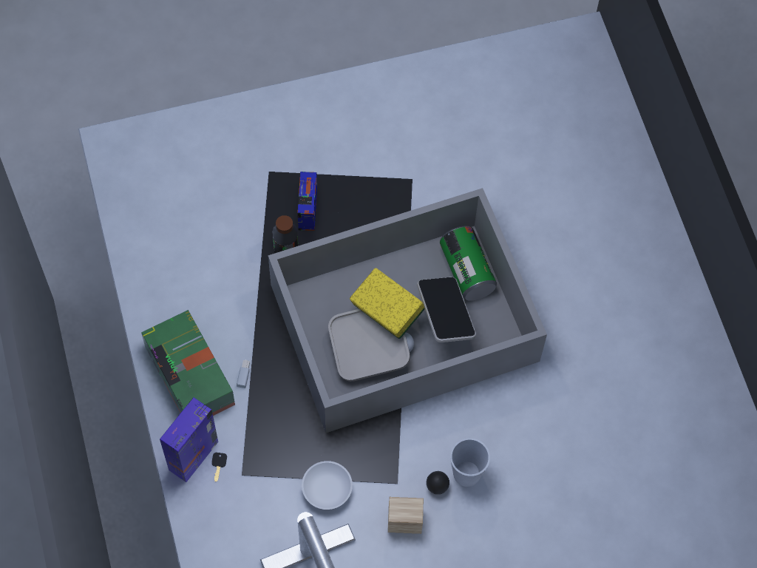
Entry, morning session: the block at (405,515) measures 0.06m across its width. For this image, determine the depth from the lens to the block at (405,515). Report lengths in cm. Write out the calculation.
Actual span = 6.0 cm (your figure)
Edges: (388, 514), (422, 516)
Span in the image = sqrt((422 - 388)^2 + (516 - 514)^2) = 34 px
Focal length: about 1690 px
Distance = focal length * actual span / span in the image = 1690 * 6.0 / 34 = 298.2 cm
